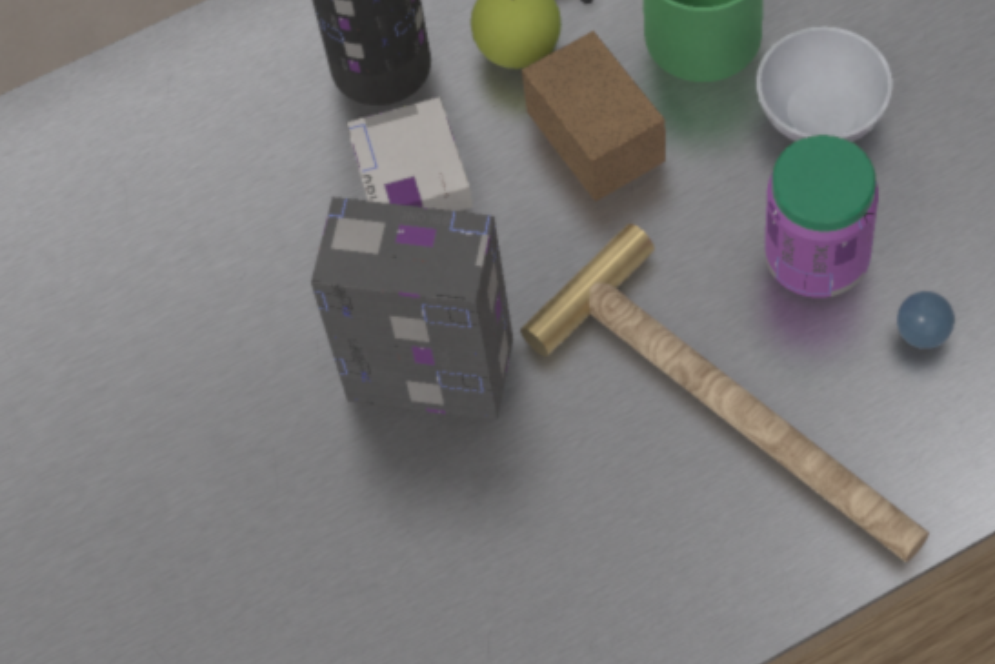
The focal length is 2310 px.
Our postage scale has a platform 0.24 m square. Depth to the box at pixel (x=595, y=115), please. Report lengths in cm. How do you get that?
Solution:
Physical size ≈ 10.8 cm
Edge pixels: (549, 54), (640, 174)
Size in pixels = √((640 - 549)² + (174 - 54)²) = 151 px
Distance = focal length · physical size / size in pixels = 2310 · 10.8 / 151 = 165.2 cm
